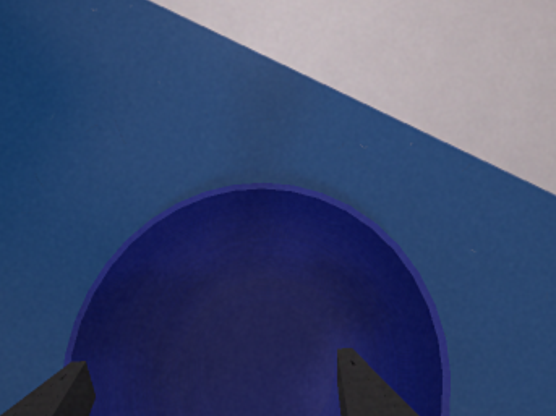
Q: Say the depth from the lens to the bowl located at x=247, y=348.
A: 0.258m
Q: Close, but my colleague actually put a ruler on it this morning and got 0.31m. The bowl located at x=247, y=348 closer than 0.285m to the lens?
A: no
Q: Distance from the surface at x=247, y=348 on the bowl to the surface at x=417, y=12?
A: 1.191m
